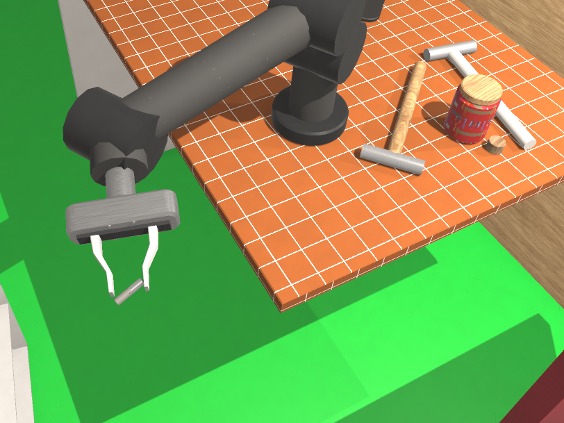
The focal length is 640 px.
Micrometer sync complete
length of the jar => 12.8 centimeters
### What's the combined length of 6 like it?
Going by the figure you gave, it's 76.8 centimeters.

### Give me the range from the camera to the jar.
113.2 centimeters.

